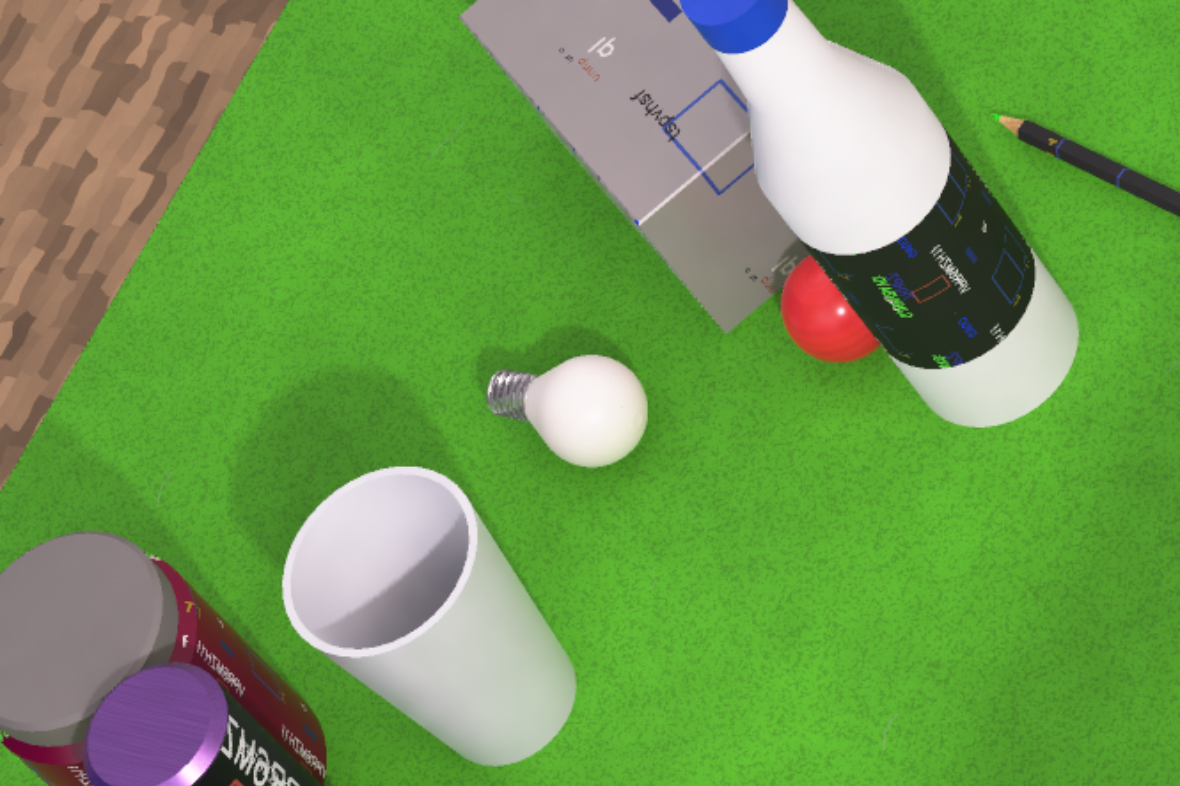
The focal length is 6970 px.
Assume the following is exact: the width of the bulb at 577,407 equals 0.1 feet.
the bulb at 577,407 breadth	0.1 feet
